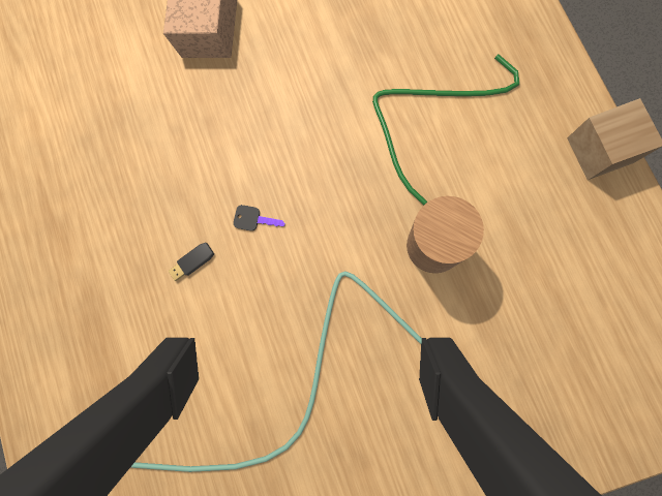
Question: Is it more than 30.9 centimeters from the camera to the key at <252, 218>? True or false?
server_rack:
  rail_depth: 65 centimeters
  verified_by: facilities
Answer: True

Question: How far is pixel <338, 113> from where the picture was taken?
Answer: 42.7 centimeters

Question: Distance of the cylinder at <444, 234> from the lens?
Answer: 32 centimeters

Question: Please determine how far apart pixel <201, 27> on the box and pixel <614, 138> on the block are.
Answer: 37.8 centimeters

